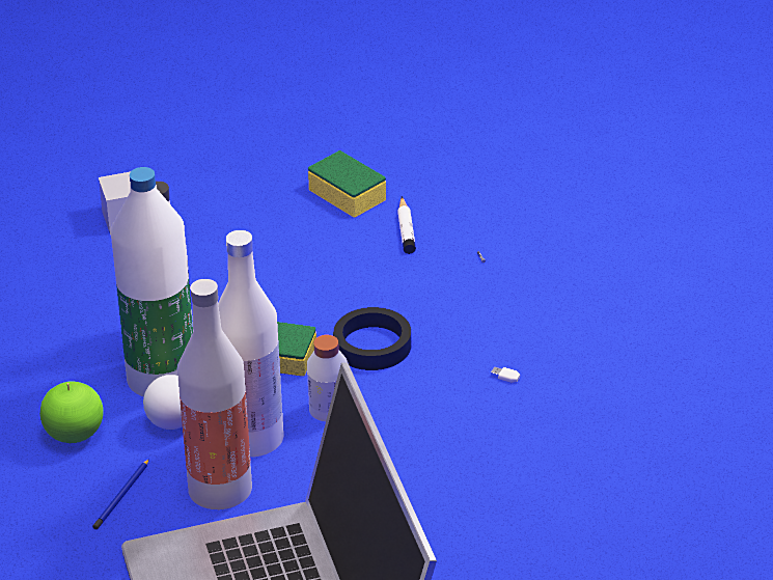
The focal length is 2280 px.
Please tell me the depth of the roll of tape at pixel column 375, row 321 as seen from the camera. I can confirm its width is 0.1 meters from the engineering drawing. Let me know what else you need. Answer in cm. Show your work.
Physical span = 10.0 cm (as stated)
Opposite edges: (337, 338), (411, 338)
Span in the image = 411 - 337 = 74 px
Distance from the camera = focal length * physical span / span in the image = 2280 * 10.0 / 74 = 308.1 cm
